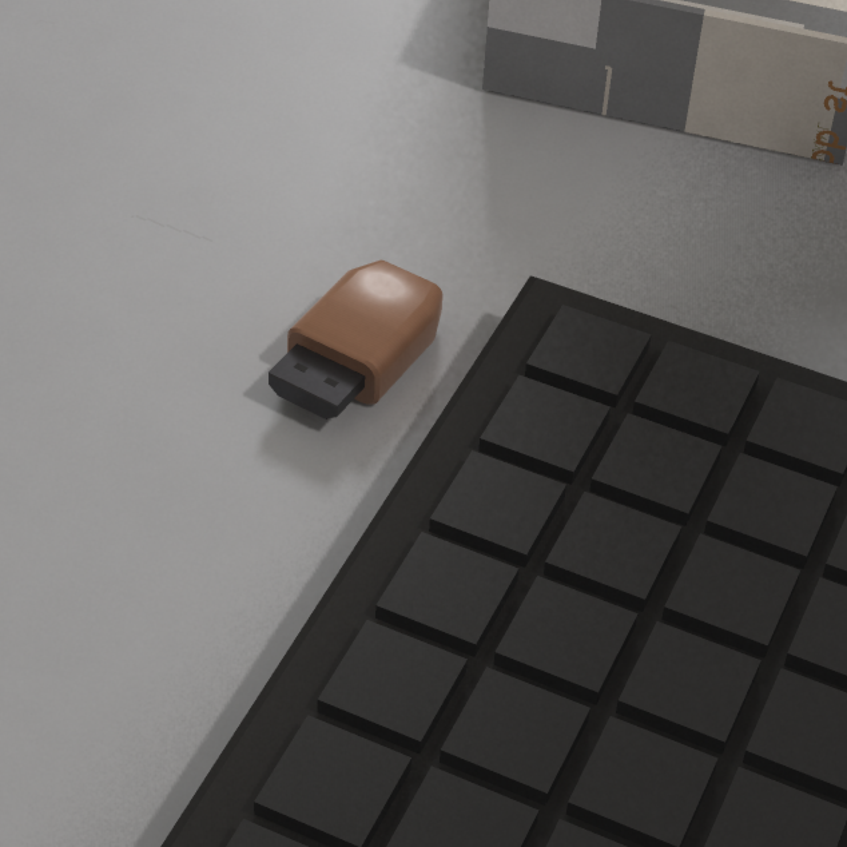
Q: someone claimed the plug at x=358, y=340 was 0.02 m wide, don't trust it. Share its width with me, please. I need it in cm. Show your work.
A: Depth ≈ 36.4 cm
Endpoints: (318, 301), (396, 380)
Span in the image = √((396 − 318)² + (380 − 301)²) = 111 px
Focal length ≈ 2130 px
Physical span = depth × span in the image ÷ focal length = 36.4 × 111 ÷ 2130 = 1.9 cm
